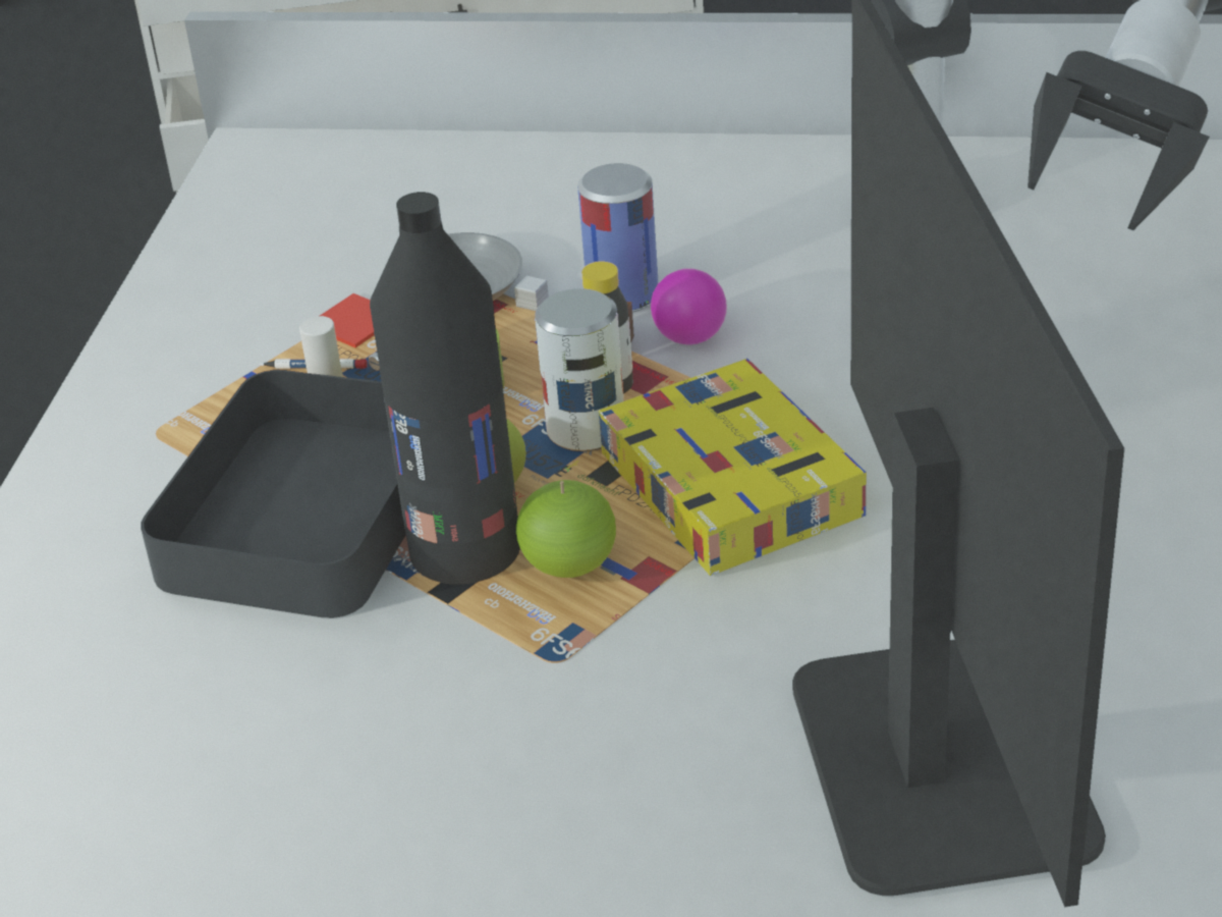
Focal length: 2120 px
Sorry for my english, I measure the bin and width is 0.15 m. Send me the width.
The stated value is 0.15 m.
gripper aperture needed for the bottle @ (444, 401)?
0.07 m
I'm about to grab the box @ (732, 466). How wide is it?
0.12 m
